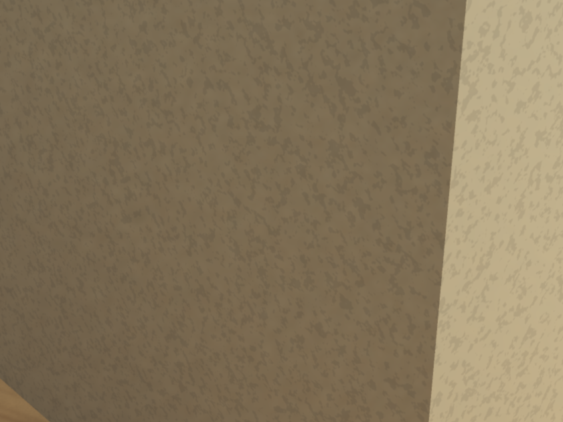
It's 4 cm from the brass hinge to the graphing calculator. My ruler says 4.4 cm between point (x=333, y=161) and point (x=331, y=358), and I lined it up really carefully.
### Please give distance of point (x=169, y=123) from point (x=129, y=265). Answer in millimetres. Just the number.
48

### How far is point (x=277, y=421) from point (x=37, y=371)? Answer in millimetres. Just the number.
114

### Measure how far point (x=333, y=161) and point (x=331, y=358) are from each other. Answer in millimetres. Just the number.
44

